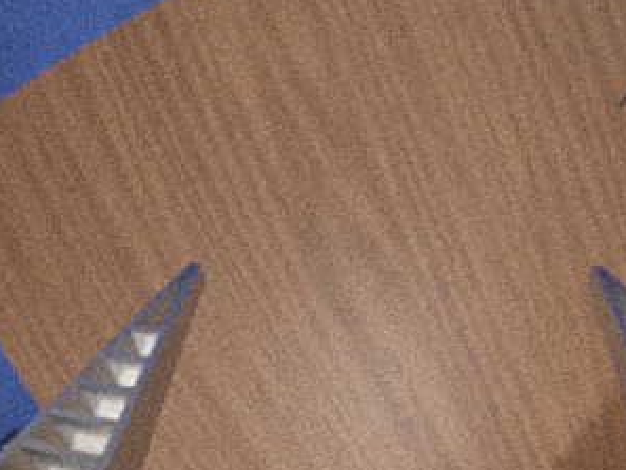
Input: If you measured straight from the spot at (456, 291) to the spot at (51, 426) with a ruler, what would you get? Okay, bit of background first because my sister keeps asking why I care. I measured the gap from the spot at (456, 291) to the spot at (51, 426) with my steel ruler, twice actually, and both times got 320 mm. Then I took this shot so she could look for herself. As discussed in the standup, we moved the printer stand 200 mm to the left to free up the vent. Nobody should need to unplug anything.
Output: That's given as 320 mm.
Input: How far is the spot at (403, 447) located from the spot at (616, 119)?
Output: I get 303 mm.
